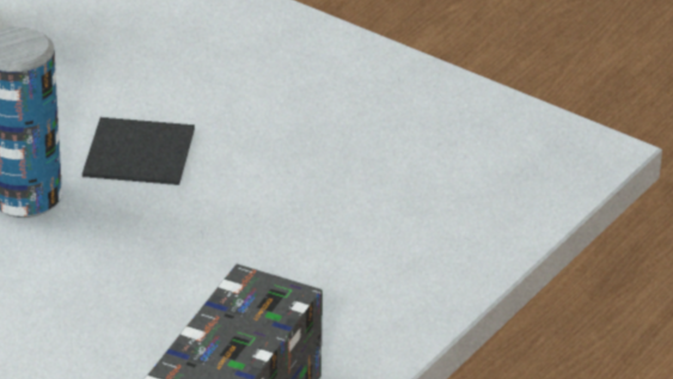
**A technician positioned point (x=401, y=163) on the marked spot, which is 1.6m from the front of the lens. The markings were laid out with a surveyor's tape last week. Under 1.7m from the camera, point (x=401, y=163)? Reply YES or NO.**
YES.

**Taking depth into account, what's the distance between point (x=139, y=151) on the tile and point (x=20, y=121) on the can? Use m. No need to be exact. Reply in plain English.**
0.1m

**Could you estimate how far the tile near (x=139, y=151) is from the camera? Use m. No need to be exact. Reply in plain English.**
The camera is 1.6m from the tile near (x=139, y=151).

